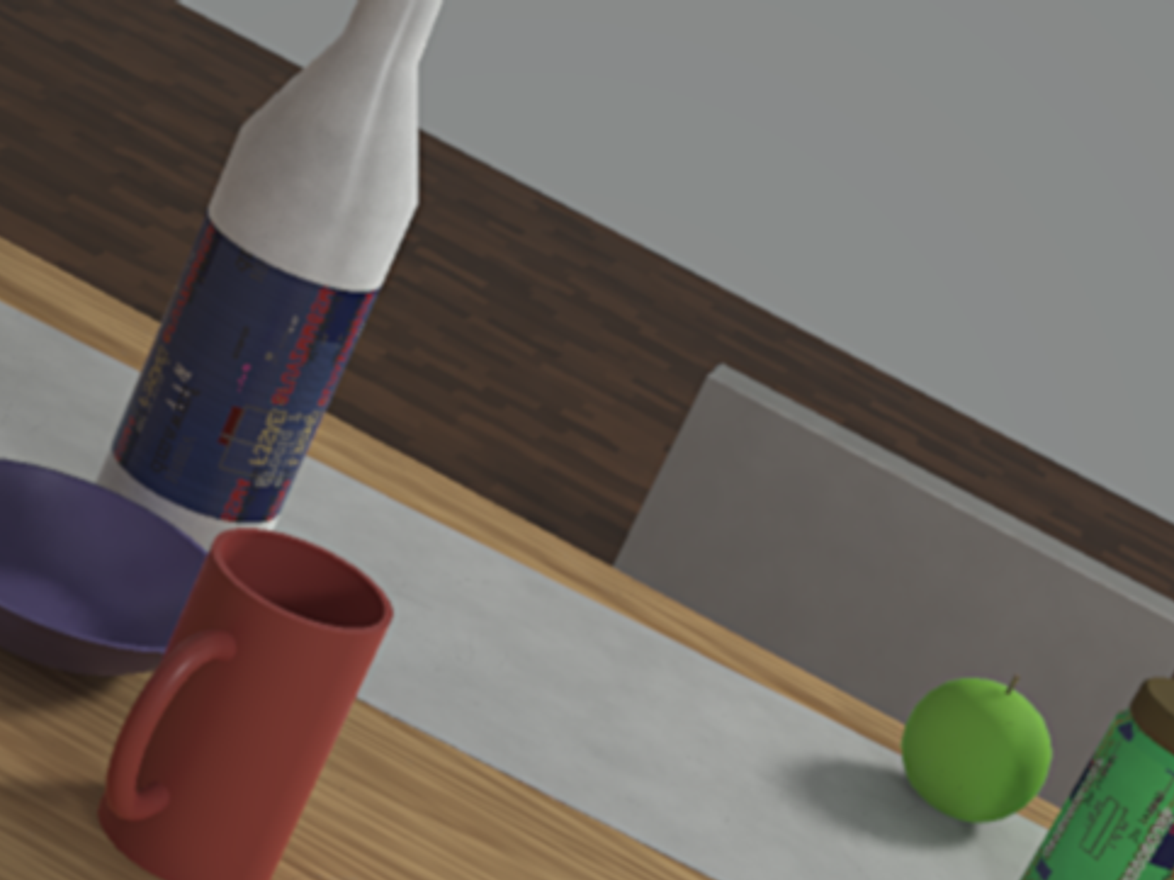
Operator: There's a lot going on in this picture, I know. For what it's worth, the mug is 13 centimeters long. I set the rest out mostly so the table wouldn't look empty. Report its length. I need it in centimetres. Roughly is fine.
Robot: 13 centimeters.
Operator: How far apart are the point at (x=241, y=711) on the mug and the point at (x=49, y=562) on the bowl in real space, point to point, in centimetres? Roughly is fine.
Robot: 22 centimeters.
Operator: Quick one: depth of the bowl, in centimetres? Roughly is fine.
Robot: 117 centimeters.
